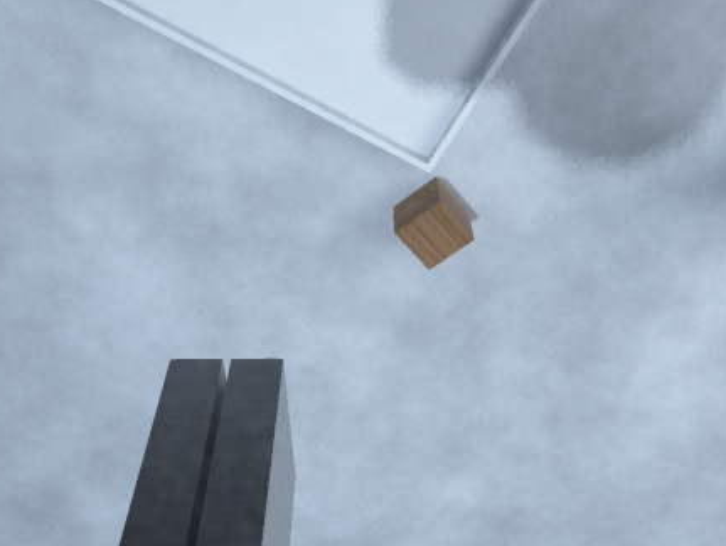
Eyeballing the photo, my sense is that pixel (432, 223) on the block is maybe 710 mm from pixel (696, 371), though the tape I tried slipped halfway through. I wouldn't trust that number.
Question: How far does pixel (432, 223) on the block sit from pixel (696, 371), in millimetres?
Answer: 202 mm

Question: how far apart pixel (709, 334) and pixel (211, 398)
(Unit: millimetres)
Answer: 419 mm

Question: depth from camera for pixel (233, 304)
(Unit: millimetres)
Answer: 424 mm

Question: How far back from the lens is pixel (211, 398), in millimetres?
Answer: 73 mm

